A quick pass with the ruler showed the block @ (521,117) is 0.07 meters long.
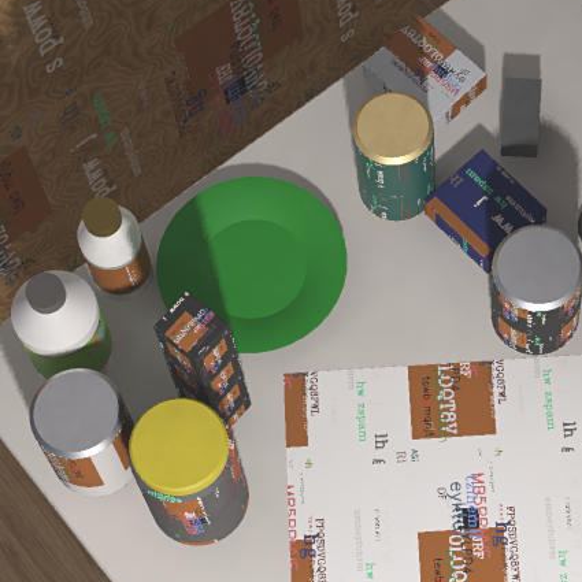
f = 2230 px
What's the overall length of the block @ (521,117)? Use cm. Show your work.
Physical size ~ 7.0 cm (your figure)
No estimate is needed, so the answer is 7.0 cm.
